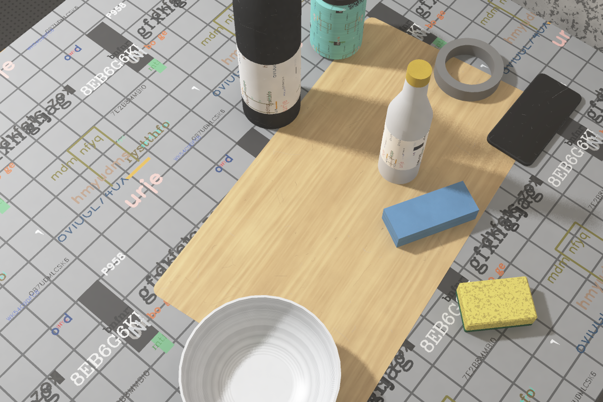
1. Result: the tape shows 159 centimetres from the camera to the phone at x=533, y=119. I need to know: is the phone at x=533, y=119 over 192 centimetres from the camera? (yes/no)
no
